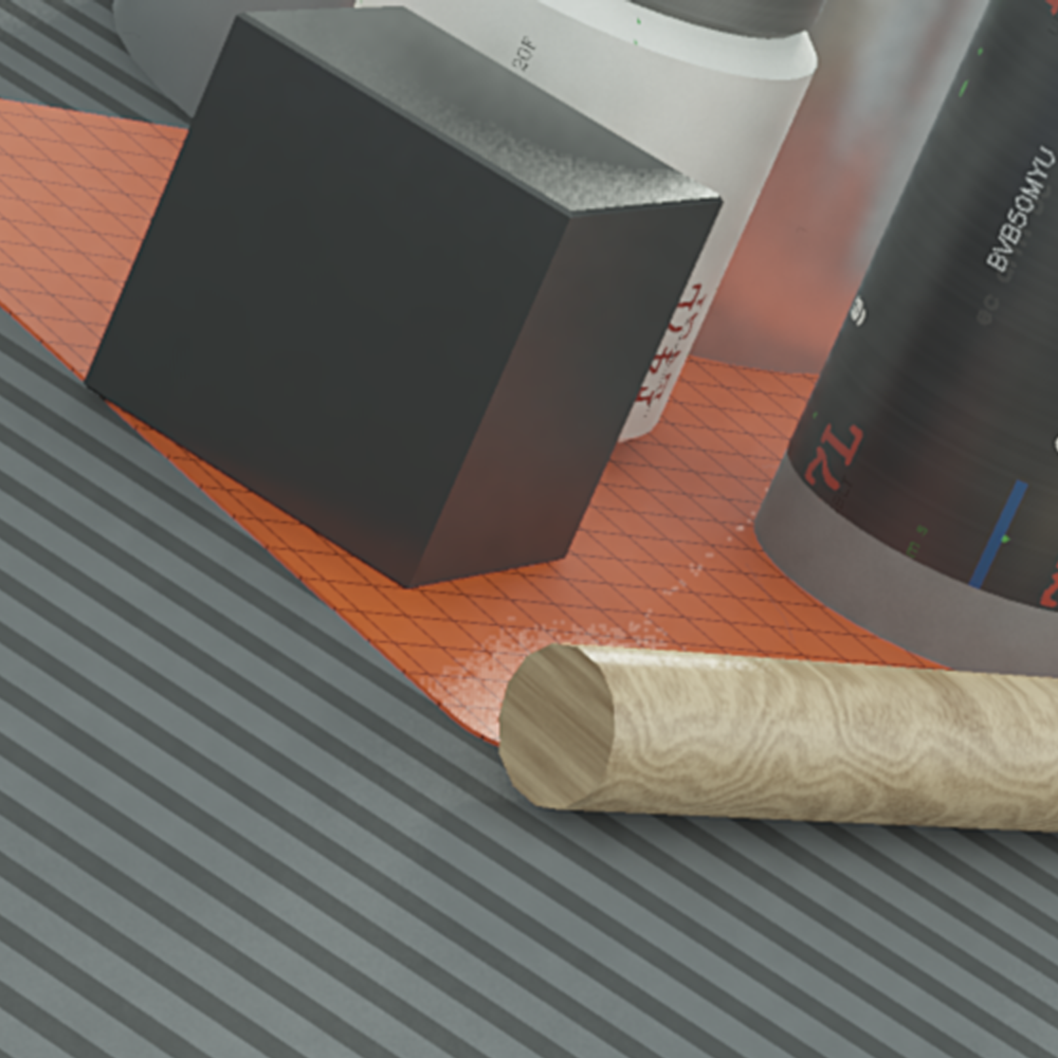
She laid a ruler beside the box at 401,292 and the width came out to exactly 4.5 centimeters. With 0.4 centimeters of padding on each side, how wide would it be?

5.3 centimeters

